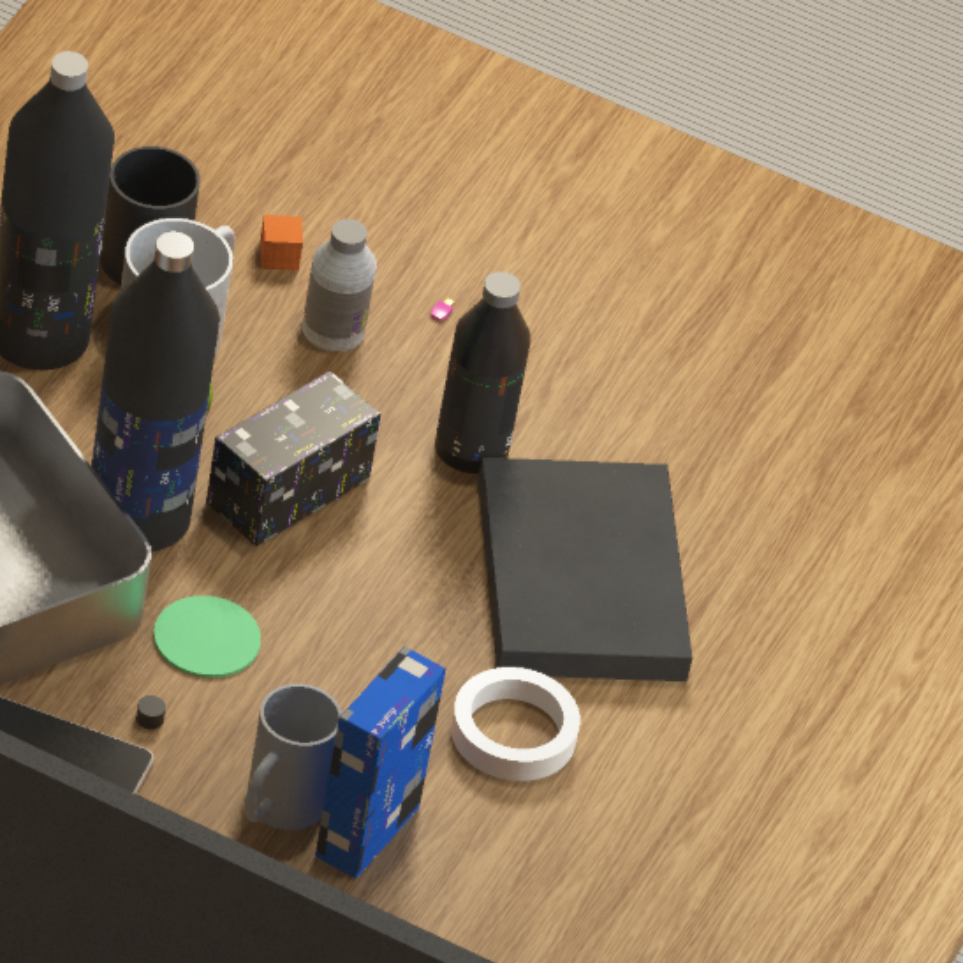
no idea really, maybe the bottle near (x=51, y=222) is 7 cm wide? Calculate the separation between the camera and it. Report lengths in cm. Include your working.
Actual size ≈ 8.6 cm
Endpoints: (1, 204), (104, 217)
Apparent size = sqrt((104 - 1)^2 + (217 - 204)^2) = 104 px
Focal length ≈ 6570 px
Depth = focal length * actual size / apparent size = 6570 * 8.6 / 104 = 543.3 cm
